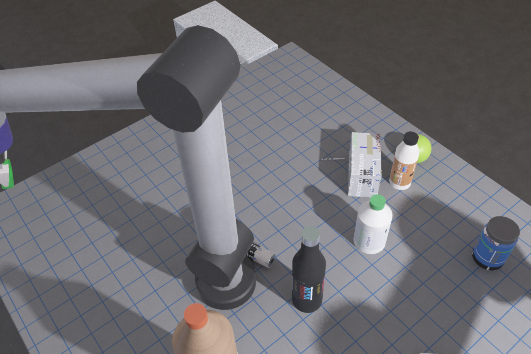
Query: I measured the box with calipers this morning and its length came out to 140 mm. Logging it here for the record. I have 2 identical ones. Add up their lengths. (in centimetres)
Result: 28
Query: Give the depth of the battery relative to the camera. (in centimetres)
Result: 99.5
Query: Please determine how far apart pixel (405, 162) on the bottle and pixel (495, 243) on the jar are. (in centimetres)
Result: 23.4
